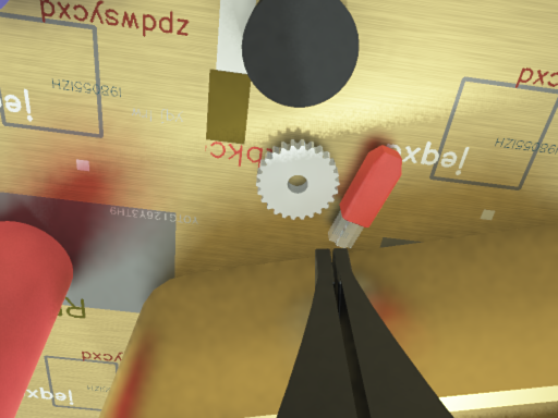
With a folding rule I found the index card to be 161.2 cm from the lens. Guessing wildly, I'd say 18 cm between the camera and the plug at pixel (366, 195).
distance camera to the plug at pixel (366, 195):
20 cm.
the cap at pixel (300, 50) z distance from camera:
16.5 cm.
